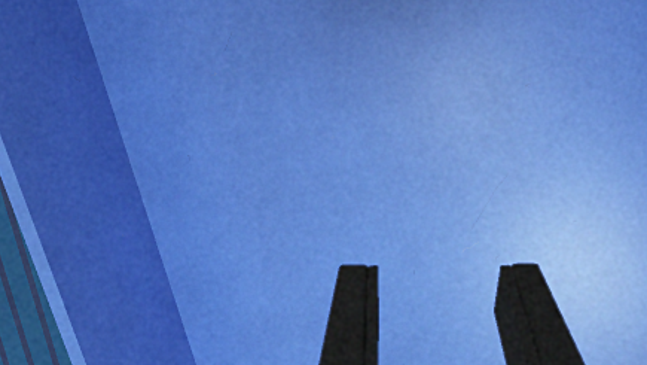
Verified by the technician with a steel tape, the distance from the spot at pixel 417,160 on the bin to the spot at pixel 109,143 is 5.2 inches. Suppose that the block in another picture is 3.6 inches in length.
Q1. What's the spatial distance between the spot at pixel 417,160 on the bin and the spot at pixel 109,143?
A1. I get 5.2 inches.

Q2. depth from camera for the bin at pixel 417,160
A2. It's 8.6 inches away.

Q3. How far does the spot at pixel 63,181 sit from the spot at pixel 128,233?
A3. 1.5 inches

